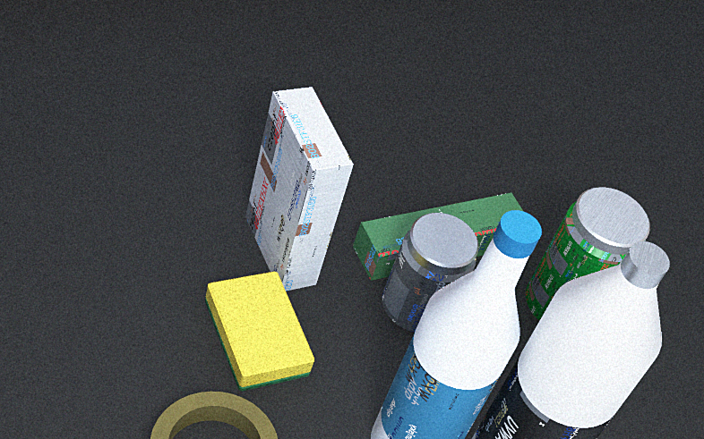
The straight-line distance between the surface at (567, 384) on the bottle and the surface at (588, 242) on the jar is 23.4 cm.
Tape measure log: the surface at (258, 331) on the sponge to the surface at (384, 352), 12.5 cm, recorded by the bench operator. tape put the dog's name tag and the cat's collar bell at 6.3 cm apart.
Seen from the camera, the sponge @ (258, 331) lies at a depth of 100.5 cm.
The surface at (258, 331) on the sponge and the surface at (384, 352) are 12.5 cm apart.
